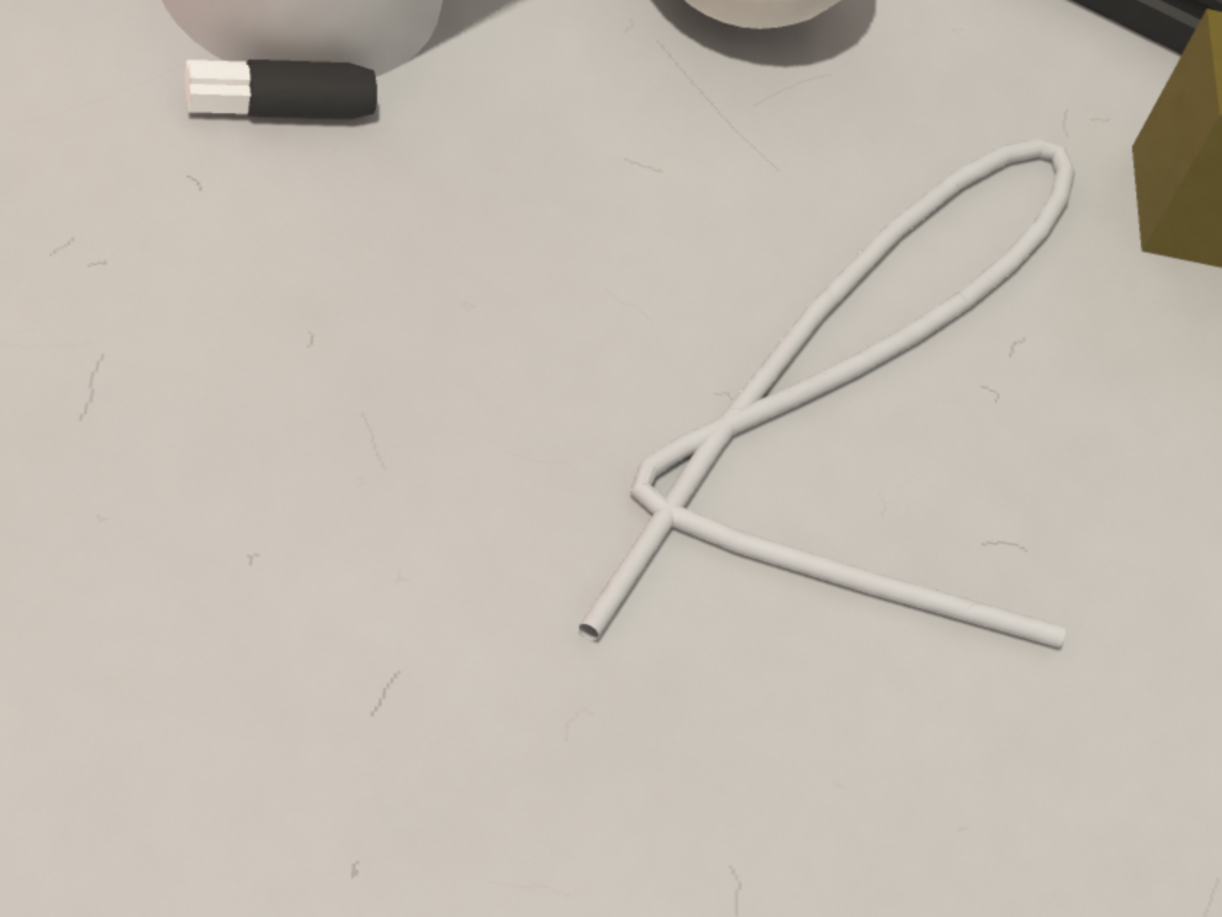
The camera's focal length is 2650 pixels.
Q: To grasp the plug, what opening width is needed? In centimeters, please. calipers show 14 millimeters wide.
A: The width of the plug is 1.4 centimetres.
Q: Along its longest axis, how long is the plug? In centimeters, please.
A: The true length of the plug, not its pixel size, is 4.8 centimetres.
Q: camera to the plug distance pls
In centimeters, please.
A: Relative to the camera, the plug sits at a depth of 66.9 centimetres.
